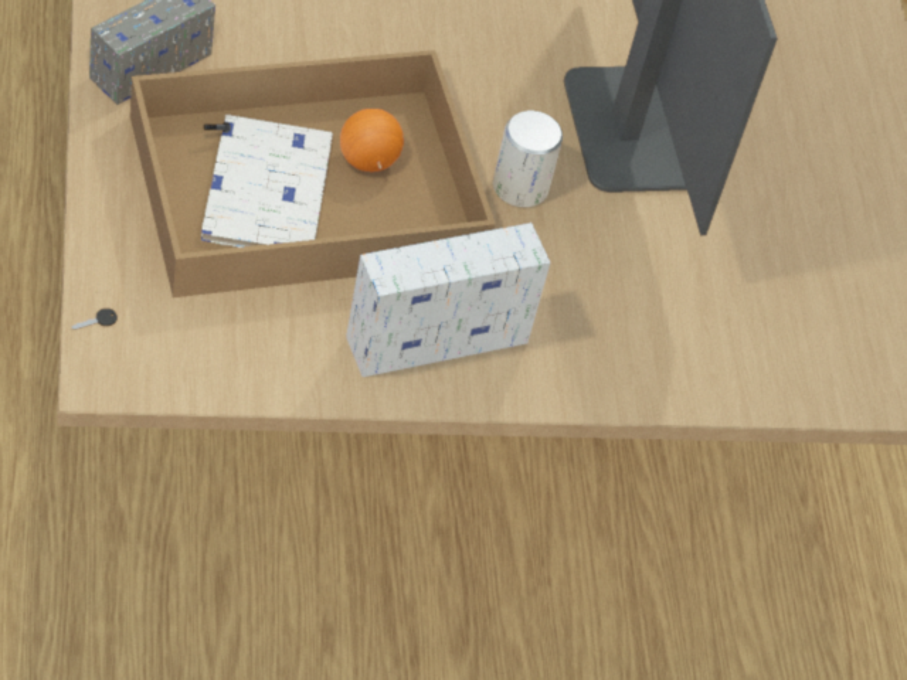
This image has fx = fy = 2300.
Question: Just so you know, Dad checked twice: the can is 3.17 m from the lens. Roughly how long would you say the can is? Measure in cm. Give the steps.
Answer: Depth ≈ 317.0 cm (given)
Edges: (514, 206), (539, 112)
Span in pixels = √((539 - 514)² + (206 - 112)²) = 97 px
Real span = depth · span in pixels / focal length = 317.0 · 97 / 2300 = 13.4 cm
